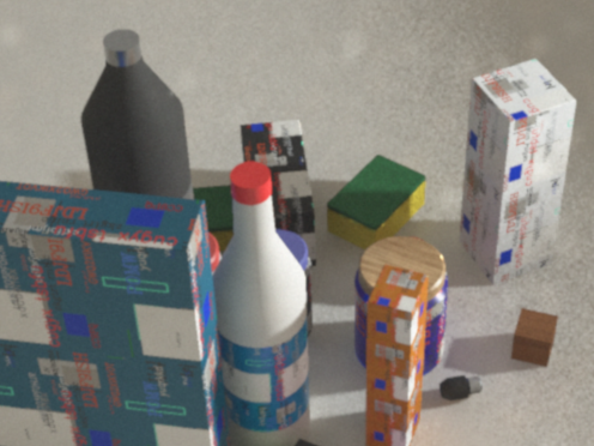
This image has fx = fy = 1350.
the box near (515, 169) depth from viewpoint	48 inches
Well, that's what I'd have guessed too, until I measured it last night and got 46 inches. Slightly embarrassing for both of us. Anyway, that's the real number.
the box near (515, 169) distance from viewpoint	46 inches
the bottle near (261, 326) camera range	40 inches
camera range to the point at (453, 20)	62 inches
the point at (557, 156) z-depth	47 inches
